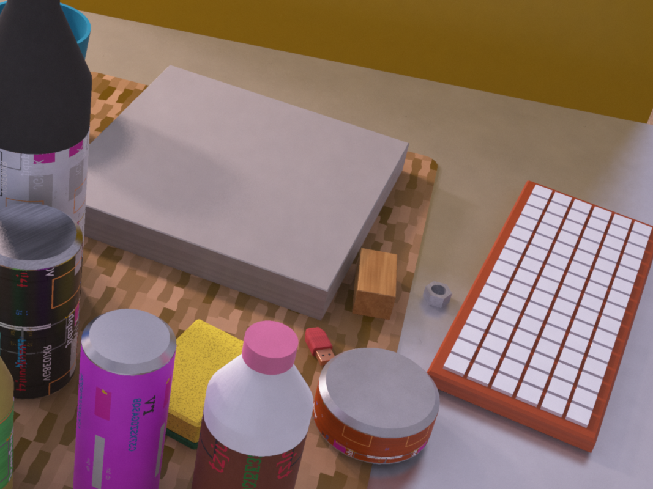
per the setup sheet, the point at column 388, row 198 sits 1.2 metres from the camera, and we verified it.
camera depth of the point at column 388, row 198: 1.2 metres.
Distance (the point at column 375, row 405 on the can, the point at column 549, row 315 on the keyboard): 0.243 metres.
